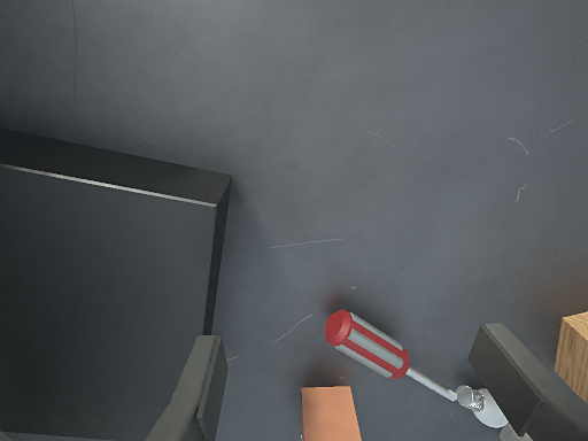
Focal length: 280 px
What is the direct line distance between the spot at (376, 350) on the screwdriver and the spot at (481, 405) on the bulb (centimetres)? 10.9
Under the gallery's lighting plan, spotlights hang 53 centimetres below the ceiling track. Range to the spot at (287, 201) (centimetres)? 14.5
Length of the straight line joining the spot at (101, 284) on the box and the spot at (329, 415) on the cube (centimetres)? 17.1
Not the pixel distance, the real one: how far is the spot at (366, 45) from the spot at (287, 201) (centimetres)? 7.5
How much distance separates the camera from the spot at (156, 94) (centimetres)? 12
